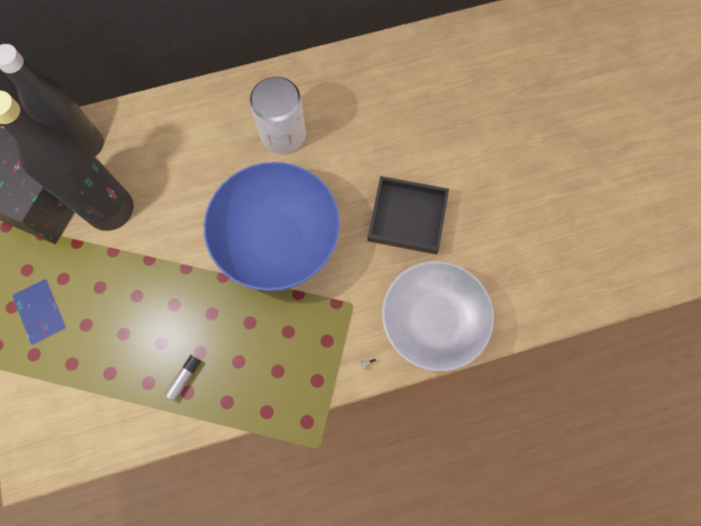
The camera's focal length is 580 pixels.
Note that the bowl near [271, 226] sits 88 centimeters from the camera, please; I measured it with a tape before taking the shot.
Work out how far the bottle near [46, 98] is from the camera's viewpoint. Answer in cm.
77 centimeters.
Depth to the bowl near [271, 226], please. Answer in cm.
88 centimeters.
